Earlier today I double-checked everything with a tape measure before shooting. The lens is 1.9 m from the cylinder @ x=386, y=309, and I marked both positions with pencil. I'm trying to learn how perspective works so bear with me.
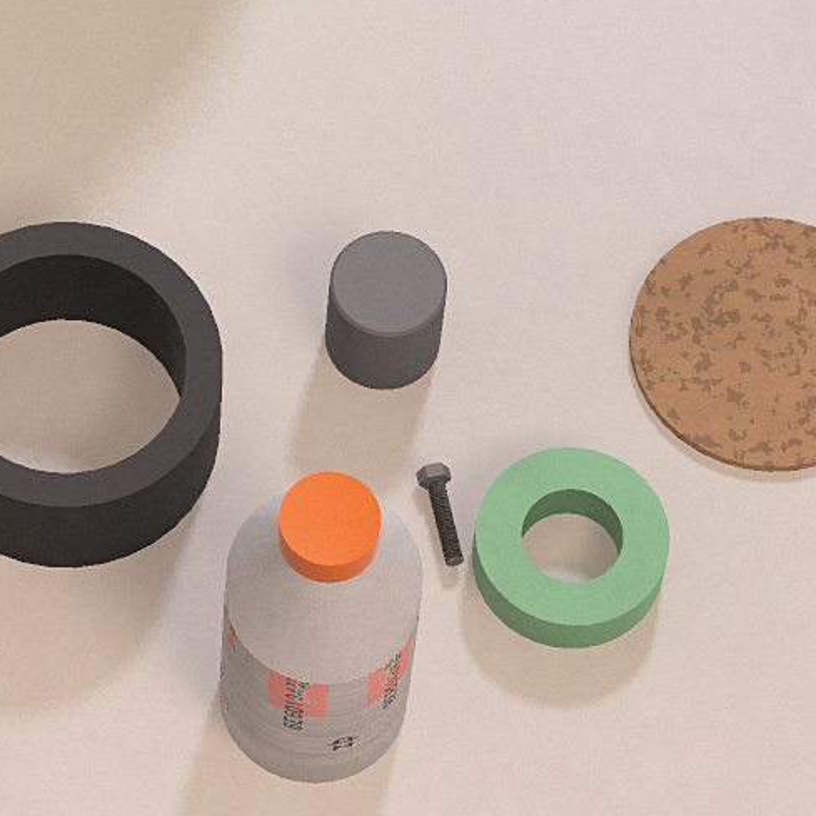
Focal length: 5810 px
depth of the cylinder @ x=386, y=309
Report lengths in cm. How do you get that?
Depth = 190.0 cm (your figure)
Answer: 190.0 cm
